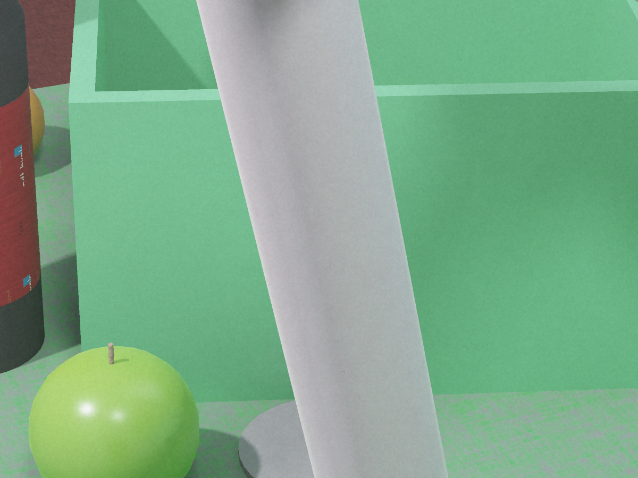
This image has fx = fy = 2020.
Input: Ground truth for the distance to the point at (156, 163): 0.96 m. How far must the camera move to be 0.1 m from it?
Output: Going by the figure you gave, it's 0.86 m.
